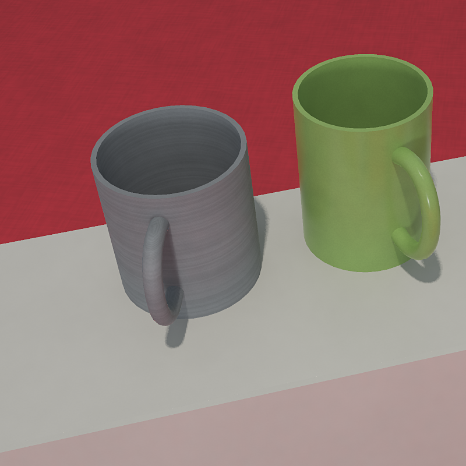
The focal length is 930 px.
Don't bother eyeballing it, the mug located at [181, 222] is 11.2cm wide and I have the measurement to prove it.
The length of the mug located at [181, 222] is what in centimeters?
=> 16.8
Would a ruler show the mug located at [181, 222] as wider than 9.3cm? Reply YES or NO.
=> YES
